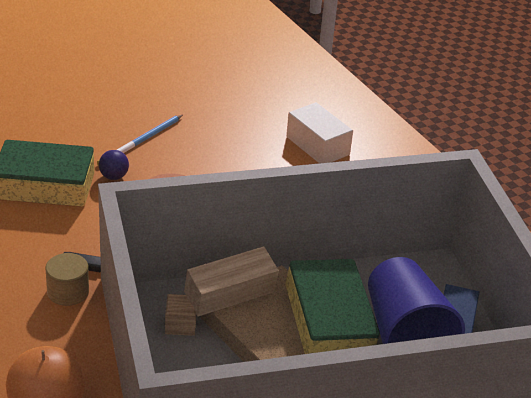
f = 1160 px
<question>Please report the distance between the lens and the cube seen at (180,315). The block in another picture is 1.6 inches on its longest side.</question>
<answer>42.7 inches.</answer>
